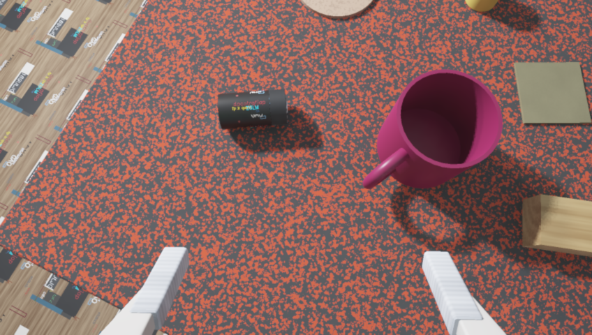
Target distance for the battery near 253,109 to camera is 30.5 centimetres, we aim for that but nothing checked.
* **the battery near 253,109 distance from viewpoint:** 35.3 centimetres
